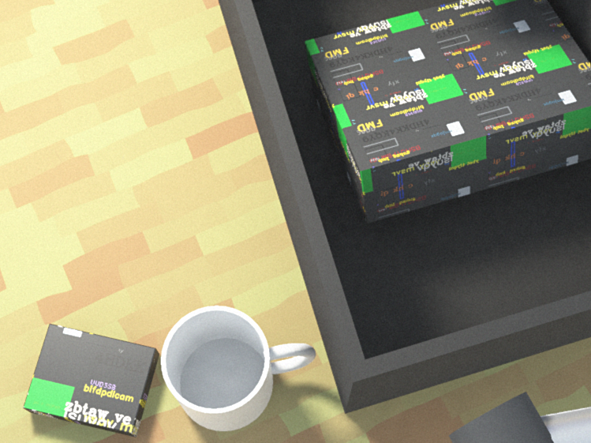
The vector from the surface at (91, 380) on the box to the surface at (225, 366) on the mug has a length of 110 millimetres.
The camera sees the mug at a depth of 987 millimetres.
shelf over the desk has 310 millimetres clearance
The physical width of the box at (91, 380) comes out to 94 millimetres.
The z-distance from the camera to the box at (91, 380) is 954 millimetres.
